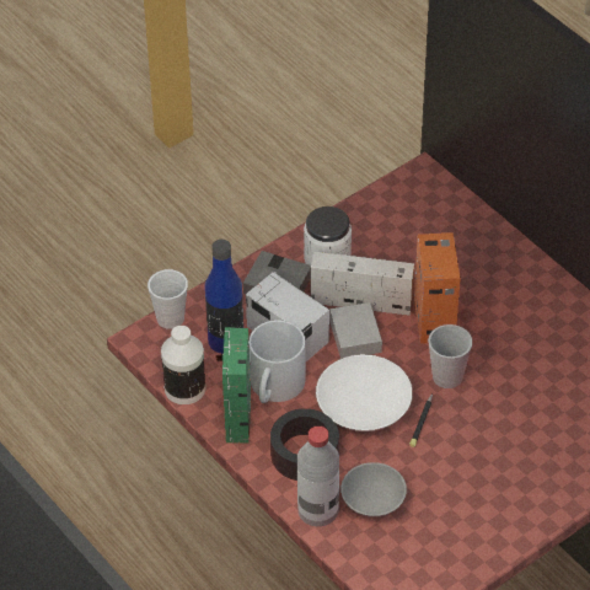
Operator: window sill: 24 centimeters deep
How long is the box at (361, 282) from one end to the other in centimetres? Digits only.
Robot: 17
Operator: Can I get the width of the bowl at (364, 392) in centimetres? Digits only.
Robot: 15
